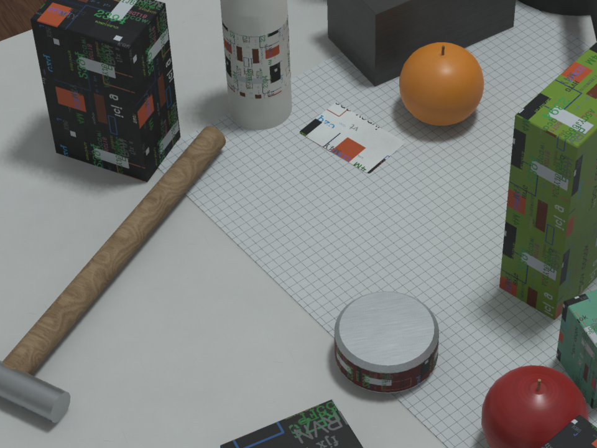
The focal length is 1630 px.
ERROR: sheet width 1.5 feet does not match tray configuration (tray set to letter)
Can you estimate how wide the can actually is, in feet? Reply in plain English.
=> My estimate is 0.3 feet.
